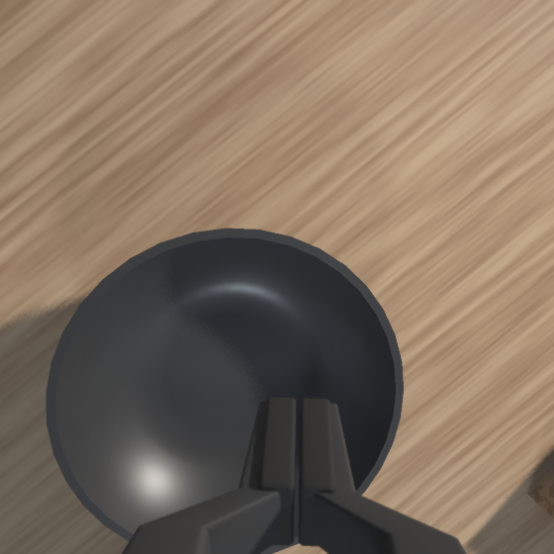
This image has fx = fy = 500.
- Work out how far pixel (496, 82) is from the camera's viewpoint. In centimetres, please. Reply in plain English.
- The camera is 19.5 cm from pixel (496, 82).
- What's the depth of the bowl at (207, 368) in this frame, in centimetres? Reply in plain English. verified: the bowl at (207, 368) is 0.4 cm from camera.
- About 19.4 cm, going by the photo. Is 0.4 cm a typo?
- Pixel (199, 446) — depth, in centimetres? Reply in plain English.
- The camera is 20 cm from pixel (199, 446).
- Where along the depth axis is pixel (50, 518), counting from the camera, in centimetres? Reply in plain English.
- 20 cm, roughly.
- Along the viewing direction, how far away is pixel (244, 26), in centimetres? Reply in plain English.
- It's roughly 17.7 cm from the lens.
